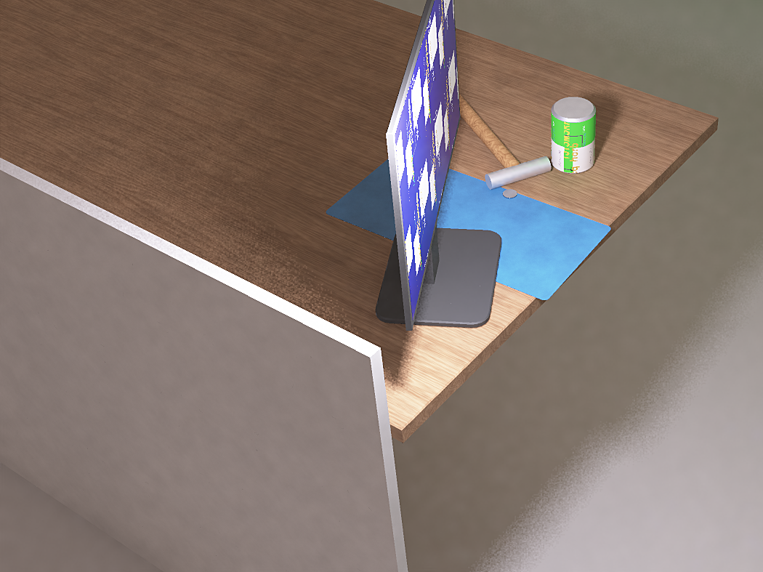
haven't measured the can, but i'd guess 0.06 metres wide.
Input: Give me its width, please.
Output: Edge to edge, the can spans 0.07 metres.
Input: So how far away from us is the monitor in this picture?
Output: The depth of the monitor is 1.64 metres.
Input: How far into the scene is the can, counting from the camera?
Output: The camera is separated from the can by 2.03 metres.
